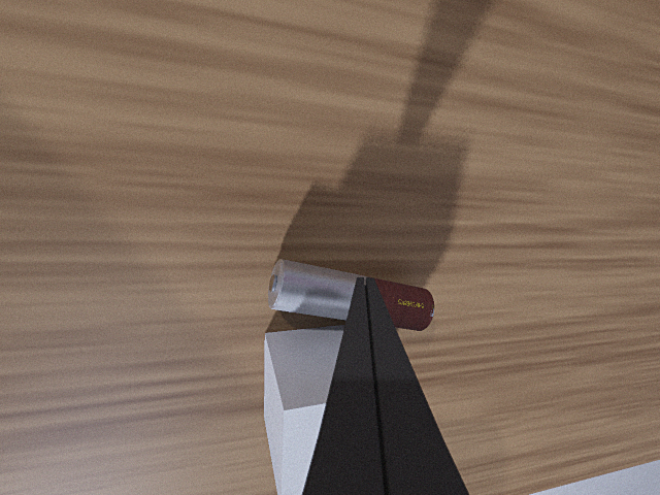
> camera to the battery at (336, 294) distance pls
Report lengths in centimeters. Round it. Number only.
13
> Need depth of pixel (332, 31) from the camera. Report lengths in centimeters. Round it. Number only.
12
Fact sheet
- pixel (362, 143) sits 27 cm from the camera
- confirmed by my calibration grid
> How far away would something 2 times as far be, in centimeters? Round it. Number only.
54
